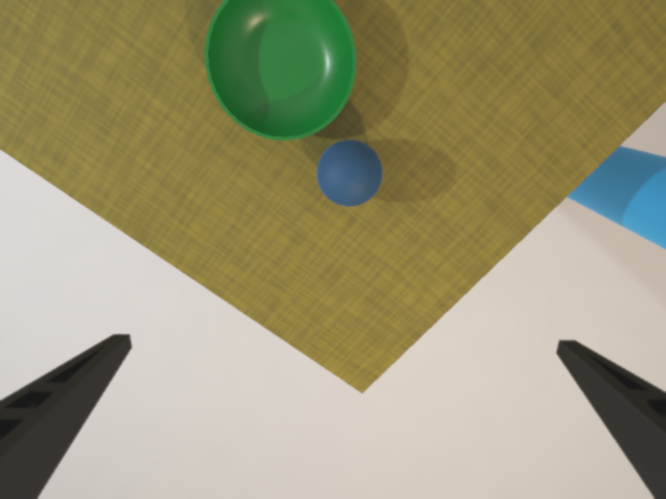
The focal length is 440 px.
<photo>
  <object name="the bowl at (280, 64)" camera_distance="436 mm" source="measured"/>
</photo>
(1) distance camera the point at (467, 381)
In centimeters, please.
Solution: 145.4
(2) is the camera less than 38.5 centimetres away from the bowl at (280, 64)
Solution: Nope
